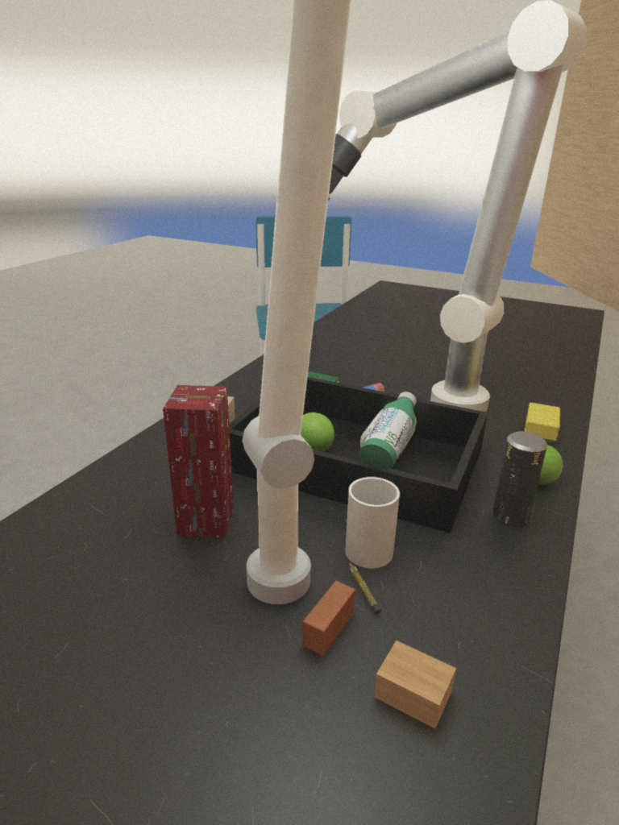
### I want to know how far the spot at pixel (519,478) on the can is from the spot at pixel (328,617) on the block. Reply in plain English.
roughly 345 mm

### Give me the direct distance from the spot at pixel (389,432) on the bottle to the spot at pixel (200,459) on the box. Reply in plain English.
Roughly 288 mm.

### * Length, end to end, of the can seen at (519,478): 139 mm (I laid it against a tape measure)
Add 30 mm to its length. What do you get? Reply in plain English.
Going by the figure you gave, it's 169 mm.

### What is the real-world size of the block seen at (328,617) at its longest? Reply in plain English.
81 mm.

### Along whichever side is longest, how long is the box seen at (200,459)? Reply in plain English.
211 mm end to end.

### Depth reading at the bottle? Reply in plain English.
The depth is 862 mm.

